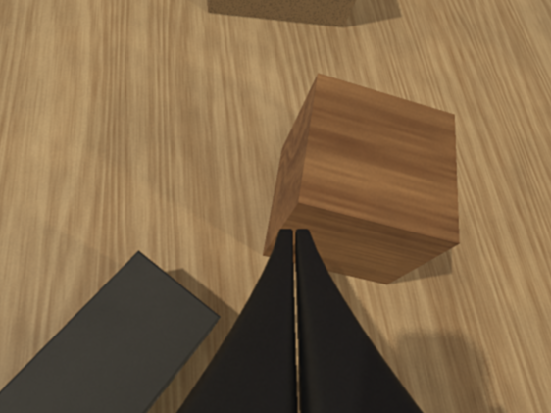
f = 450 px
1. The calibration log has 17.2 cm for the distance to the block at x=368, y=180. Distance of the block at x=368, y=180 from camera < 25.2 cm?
yes
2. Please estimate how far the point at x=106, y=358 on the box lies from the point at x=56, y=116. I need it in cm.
around 12.7 cm
